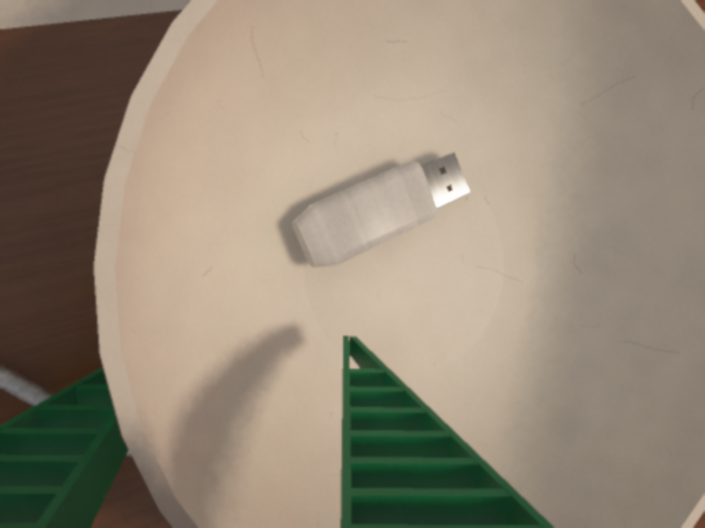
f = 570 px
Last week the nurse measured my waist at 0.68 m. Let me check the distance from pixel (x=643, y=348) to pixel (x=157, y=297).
The direct distance between pixel (x=643, y=348) and pixel (x=157, y=297) works out to 0.132 m.
